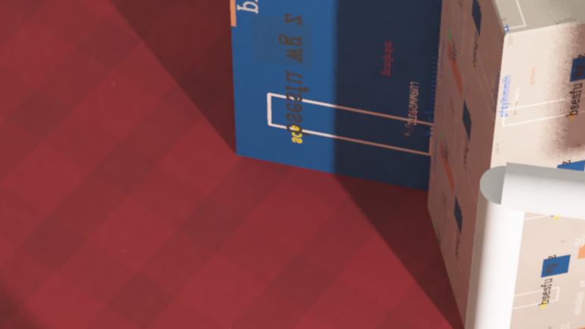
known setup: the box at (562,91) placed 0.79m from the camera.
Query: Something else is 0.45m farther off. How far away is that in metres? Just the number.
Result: 1.24
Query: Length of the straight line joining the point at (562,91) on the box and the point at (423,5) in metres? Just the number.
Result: 0.089
